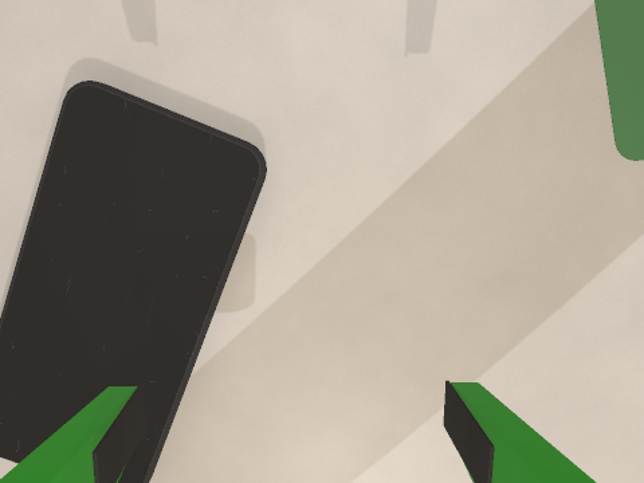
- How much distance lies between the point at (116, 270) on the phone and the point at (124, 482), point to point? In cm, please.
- 8.7 centimeters
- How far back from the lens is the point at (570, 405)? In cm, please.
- 19.2 centimeters
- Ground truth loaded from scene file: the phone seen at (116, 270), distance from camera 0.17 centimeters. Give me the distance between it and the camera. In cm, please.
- About 16.8 centimeters, going by the photo. Is 0.17 centimeters a typo?
